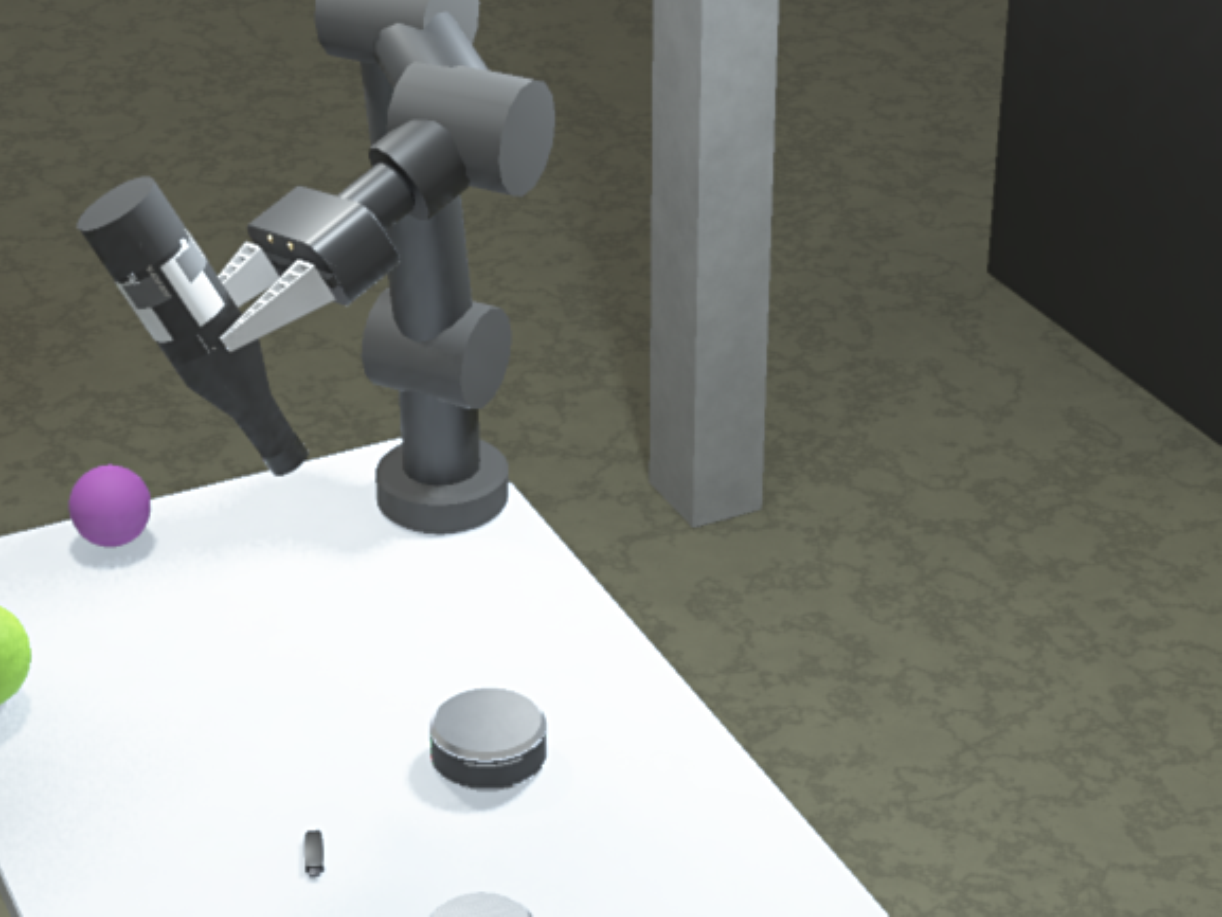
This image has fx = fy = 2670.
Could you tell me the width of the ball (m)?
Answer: I'd estimate 0.06 meters.
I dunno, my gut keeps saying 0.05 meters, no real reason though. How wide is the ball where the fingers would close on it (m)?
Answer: I'd estimate 0.06 meters.
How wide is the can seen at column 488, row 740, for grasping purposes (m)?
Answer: Something like 0.08 meters.
